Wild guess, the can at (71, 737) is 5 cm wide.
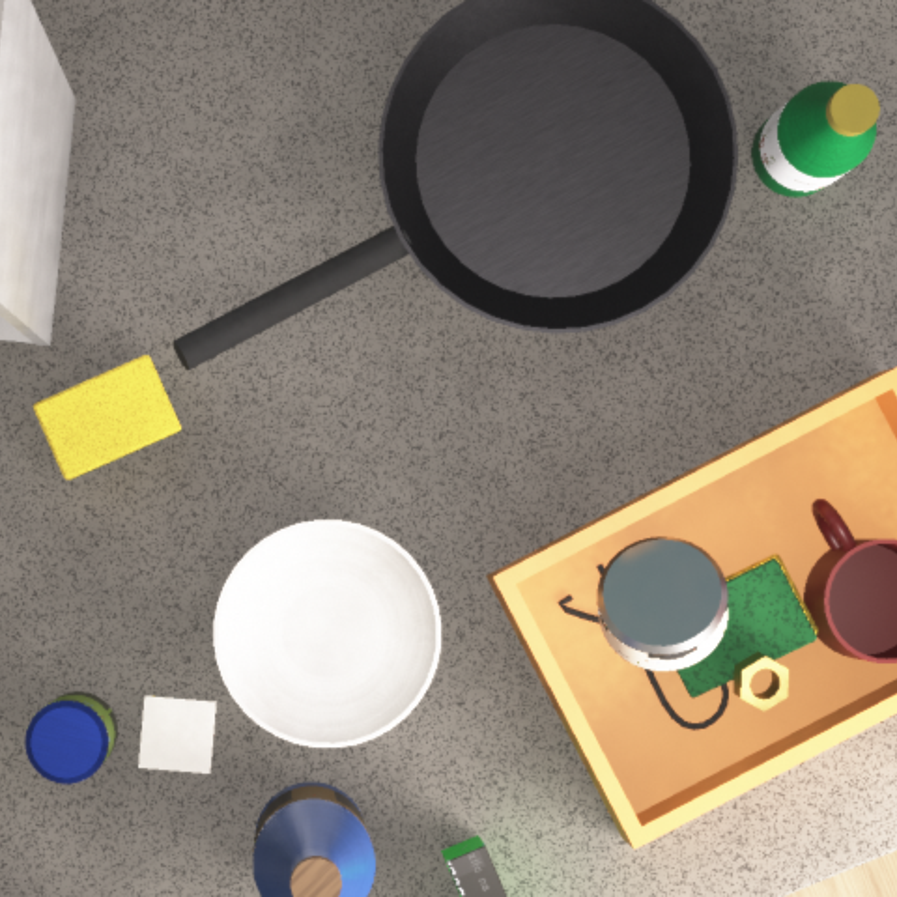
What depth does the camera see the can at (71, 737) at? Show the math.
Real size ≈ 5.2 cm
Edges: (42, 708), (100, 766)
Size in the image = sqrt((100 - 42)^2 + (766 - 708)^2) = 82 px
Focal length ≈ 3280 px
Distance from the camera = focal length * real size / size in the image = 3280 * 5.2 / 82 = 208.0 cm
